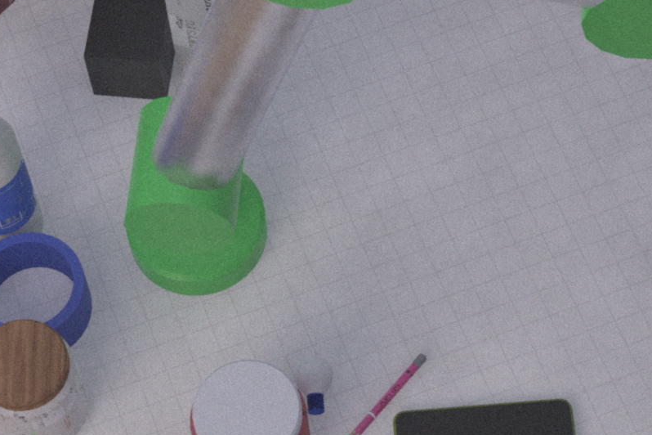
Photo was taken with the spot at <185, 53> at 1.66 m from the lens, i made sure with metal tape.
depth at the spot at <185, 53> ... 1.66 m
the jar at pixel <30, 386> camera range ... 1.49 m
